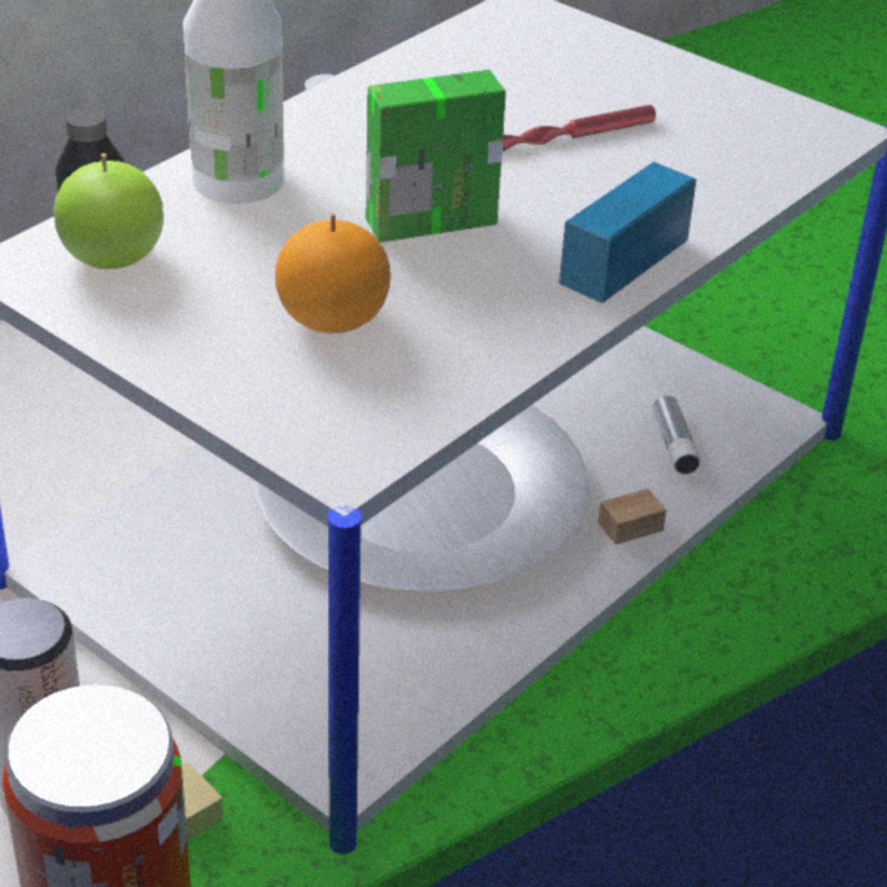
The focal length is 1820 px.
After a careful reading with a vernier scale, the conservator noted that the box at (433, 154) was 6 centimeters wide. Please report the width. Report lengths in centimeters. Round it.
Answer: 6 centimeters wide.
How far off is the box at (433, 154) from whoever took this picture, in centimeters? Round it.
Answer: It's 80 centimeters away.
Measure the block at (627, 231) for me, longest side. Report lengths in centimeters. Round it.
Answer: 7 centimeters end to end.
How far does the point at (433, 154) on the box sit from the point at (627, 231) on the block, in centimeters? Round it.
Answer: It comes to 9 centimeters.
